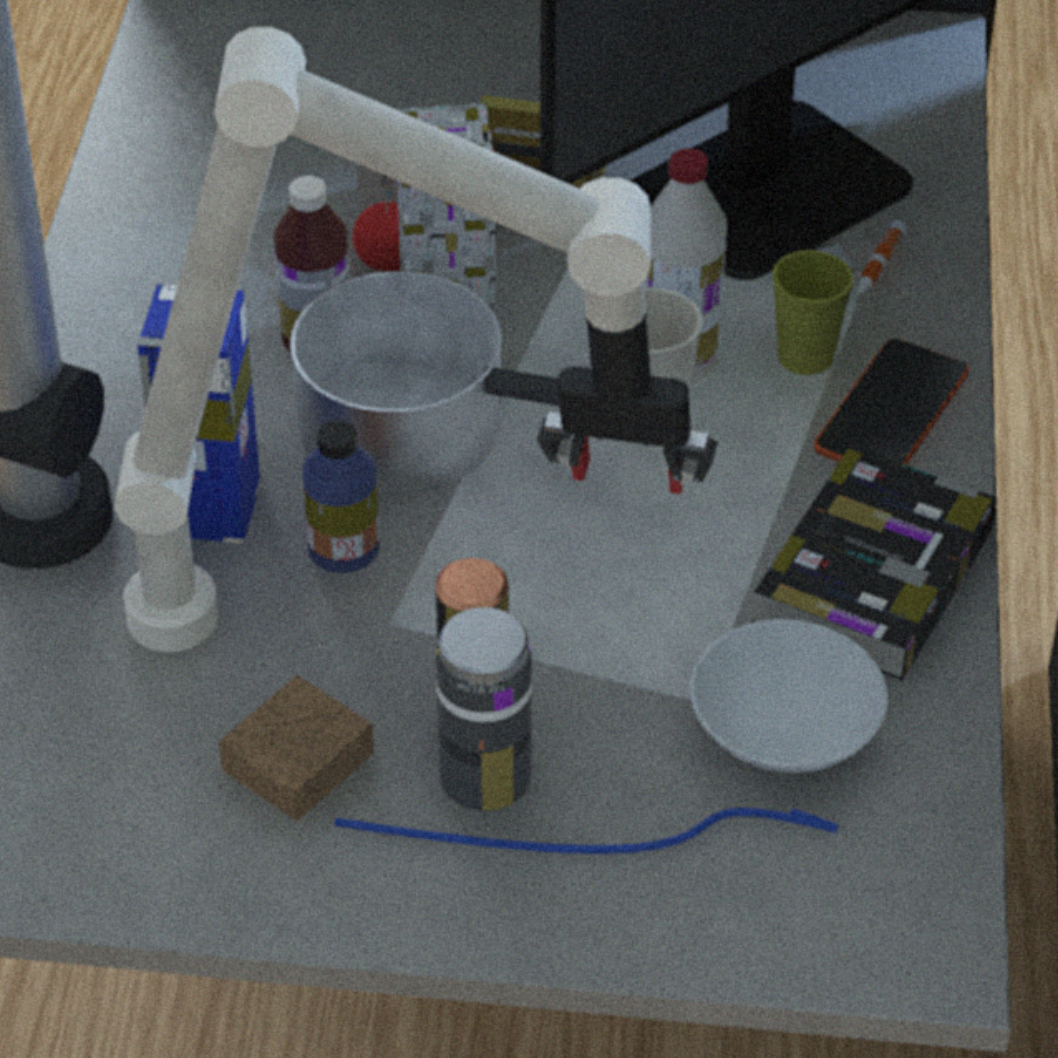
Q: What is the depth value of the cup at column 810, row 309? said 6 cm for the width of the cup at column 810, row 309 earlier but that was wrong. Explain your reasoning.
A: True size: about 5.7 cm
Opposite edges: (775, 312), (844, 312)
Size in pixels = 844 - 775 = 69 px
Focal length: about 2870 px
Depth = focal length * true size / size in pixels = 2870 * 5.7 / 69 = 237.1 cm
